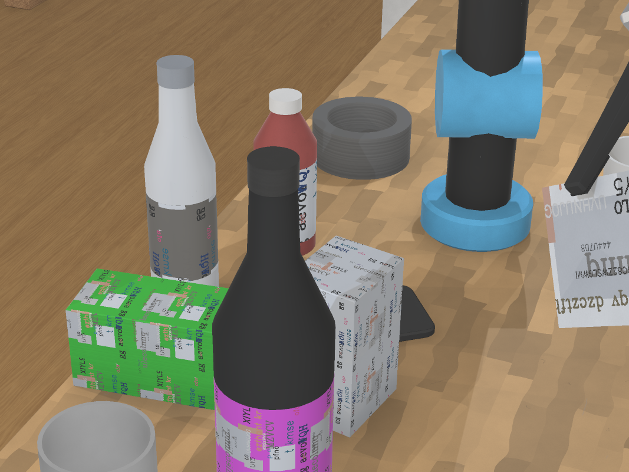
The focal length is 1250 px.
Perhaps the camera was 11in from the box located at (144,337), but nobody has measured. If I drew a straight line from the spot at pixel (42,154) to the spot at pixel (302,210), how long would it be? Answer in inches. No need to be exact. 79in.
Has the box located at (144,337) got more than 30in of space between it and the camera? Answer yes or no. Yes.
